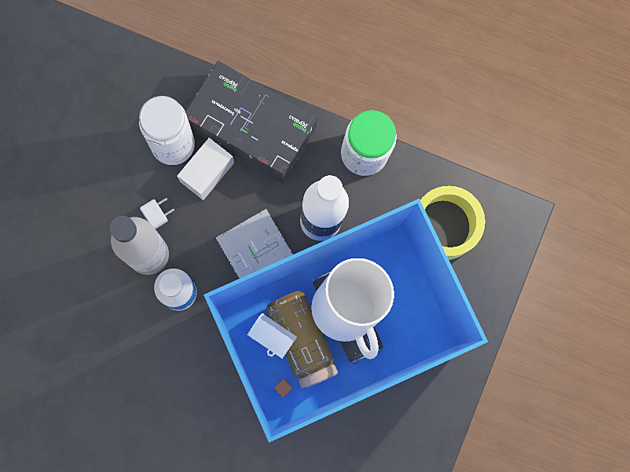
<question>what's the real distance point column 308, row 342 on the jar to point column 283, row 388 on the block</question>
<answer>I get 0.082 m.</answer>
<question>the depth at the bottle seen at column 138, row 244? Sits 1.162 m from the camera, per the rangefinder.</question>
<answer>Depth: 1.162 m.</answer>
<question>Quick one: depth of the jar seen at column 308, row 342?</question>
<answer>That's 1.264 m.</answer>
